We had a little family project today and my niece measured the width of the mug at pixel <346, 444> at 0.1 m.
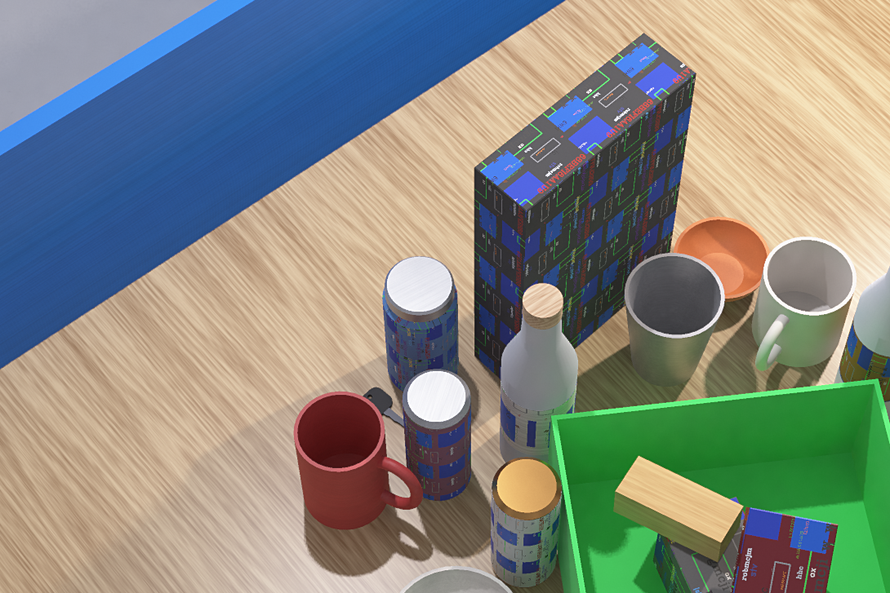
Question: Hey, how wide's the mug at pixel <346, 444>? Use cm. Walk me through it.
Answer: True size = 10.0 cm (as stated)
So the width is 10.0 cm.
